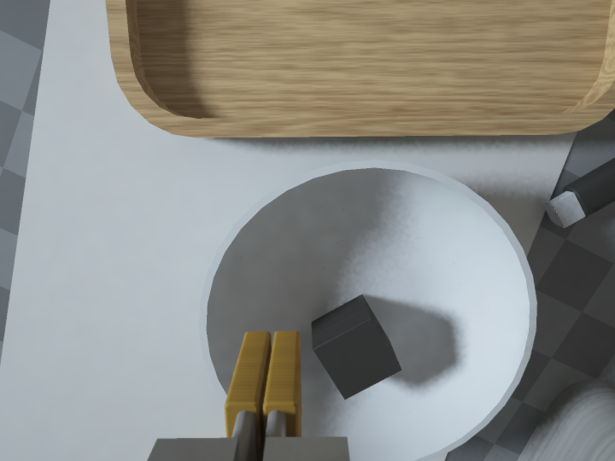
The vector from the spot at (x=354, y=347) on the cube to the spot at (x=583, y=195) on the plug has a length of 12 centimeters.
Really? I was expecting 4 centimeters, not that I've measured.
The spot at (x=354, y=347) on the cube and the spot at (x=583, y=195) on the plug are 12 centimeters apart.
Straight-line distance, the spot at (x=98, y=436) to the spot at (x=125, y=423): 1.6 centimeters.
